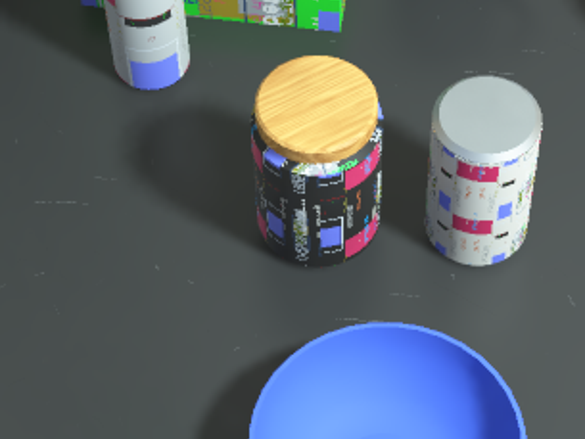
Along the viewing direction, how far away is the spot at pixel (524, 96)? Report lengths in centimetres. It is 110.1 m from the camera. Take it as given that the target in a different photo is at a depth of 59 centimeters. 110.1 m can't be right. It looks like about 110.1 centimeters.
